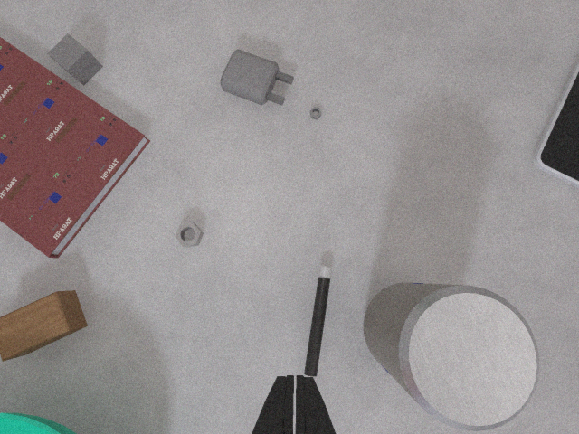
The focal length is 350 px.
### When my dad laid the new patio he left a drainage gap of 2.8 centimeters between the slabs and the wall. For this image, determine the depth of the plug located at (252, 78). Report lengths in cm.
30.9

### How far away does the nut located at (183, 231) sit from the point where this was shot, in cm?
30.2

